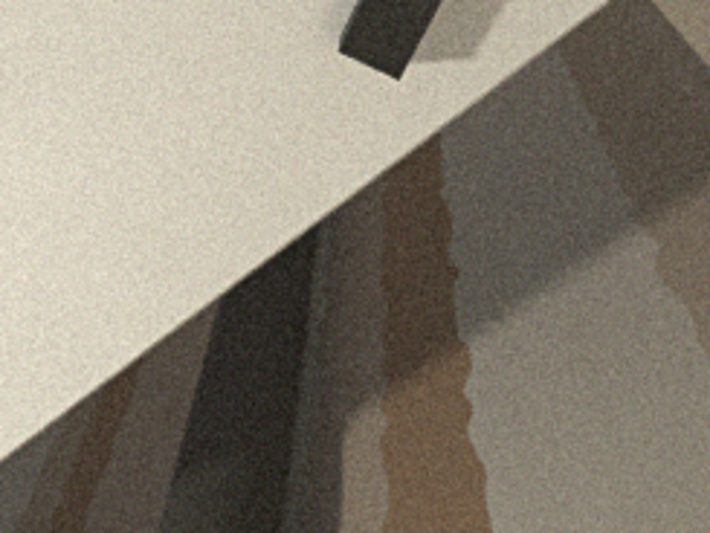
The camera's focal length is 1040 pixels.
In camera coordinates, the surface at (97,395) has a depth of 55 inches.
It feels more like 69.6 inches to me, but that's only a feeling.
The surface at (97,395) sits 55 inches from the camera.
